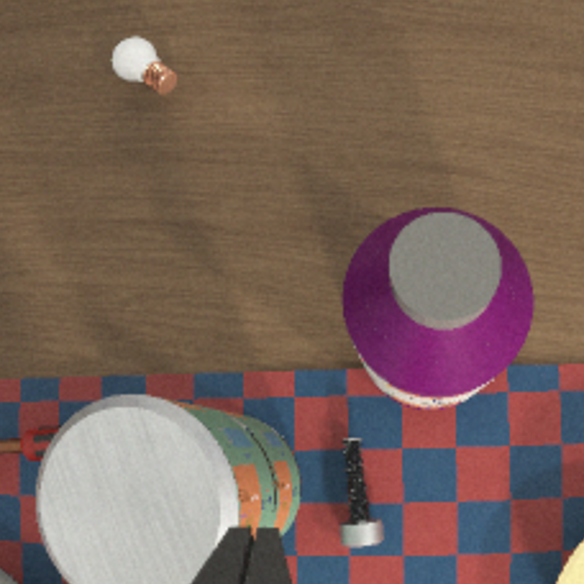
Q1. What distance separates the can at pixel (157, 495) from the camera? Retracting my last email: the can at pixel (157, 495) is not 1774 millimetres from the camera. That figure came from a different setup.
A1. 178 millimetres

